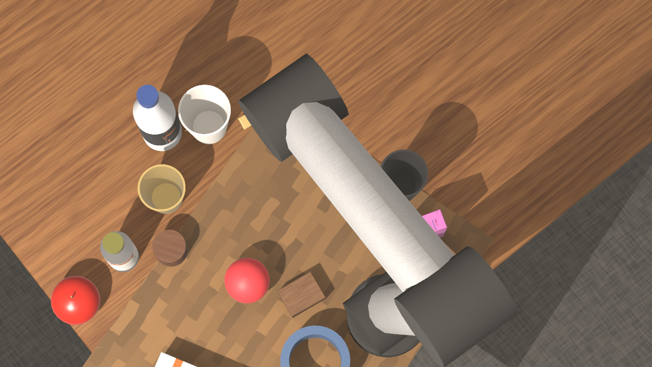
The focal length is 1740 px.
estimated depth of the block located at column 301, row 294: 2.56 m
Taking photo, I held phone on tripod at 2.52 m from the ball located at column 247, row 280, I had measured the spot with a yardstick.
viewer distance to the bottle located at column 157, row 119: 2.47 m
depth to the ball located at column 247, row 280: 2.52 m
